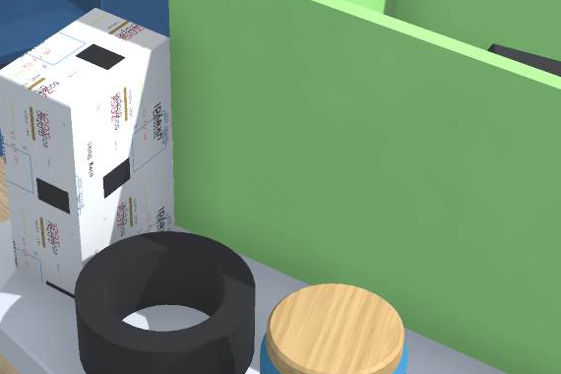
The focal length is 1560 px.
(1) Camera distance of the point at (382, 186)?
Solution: 0.96 m
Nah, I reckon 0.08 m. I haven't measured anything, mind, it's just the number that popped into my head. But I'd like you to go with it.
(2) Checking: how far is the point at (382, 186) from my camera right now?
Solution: 0.96 m
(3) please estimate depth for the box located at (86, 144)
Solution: 0.955 m
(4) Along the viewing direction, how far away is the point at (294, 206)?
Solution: 1.014 m
